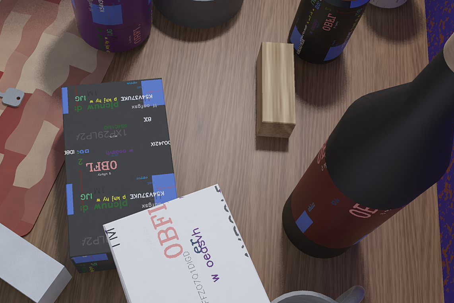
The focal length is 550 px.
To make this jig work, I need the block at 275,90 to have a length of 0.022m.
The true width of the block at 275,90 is 0.039m.
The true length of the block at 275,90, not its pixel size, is 0.102m.
